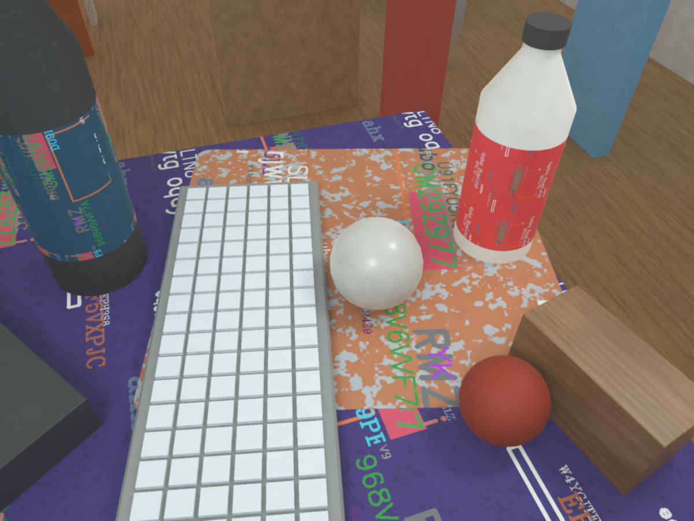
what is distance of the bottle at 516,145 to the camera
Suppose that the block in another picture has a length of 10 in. 16.1 in
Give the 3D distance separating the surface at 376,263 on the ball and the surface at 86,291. 9.2 in
